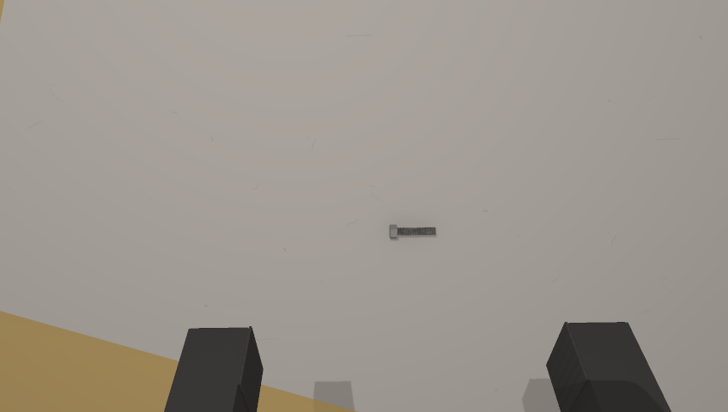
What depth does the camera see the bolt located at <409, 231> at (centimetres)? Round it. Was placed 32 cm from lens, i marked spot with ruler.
32 cm.
